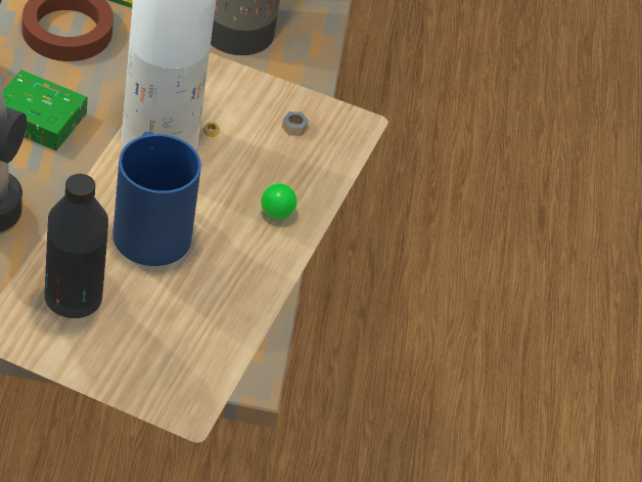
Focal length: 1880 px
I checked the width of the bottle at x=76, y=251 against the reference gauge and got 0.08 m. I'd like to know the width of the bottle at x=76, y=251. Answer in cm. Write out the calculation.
Actual size = 8.0 cm, as given
There's nothing to calculate: the width is 8.0 cm.
